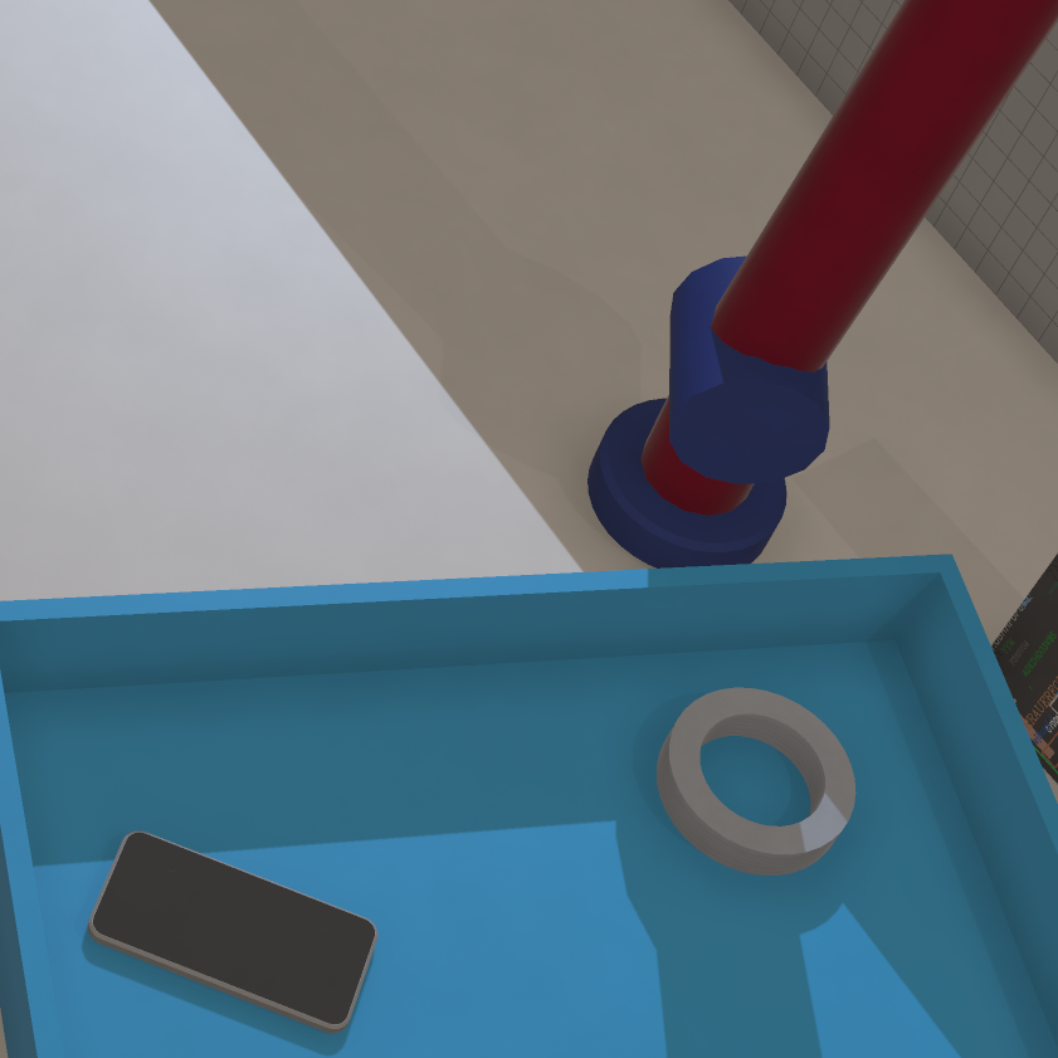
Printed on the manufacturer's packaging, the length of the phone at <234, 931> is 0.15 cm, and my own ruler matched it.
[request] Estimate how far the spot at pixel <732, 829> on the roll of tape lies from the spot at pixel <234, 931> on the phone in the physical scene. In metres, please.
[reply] 0.3 meters
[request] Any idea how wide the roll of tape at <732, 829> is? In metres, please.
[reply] 0.11 meters
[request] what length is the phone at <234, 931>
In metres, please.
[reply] Roughly 0.15 meters. The 0.15 cm figure must have the wrong number or unit.
